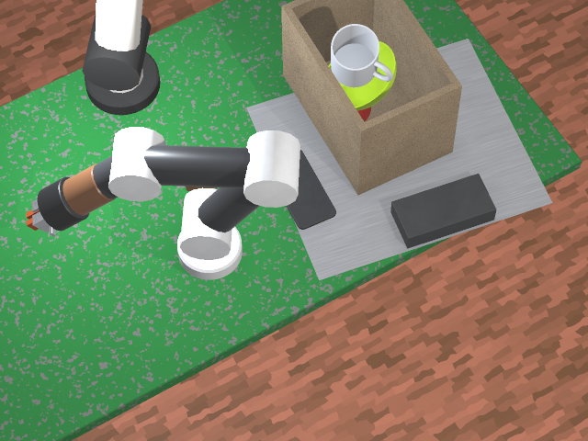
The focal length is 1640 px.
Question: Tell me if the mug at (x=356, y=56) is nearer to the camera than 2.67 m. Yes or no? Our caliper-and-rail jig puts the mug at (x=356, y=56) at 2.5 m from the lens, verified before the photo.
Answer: Yes.

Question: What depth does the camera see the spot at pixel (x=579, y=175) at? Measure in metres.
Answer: Approximately 3.22 m.

